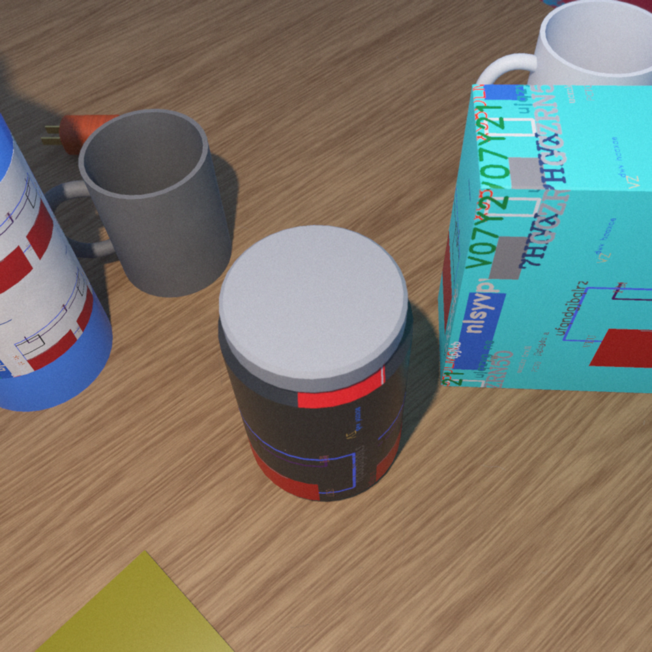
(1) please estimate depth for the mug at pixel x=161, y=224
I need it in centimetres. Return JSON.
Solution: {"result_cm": 40.5}
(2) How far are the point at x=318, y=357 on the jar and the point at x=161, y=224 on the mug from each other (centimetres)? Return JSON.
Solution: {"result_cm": 17.3}
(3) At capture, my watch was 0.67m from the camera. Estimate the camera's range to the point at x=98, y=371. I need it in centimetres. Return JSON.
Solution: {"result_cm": 43}
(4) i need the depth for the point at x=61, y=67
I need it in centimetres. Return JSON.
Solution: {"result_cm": 60.2}
